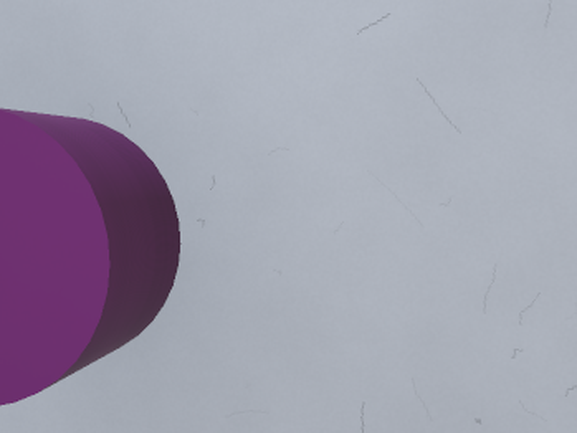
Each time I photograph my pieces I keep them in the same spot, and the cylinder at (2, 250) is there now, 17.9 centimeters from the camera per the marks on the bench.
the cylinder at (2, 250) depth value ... 17.9 centimeters
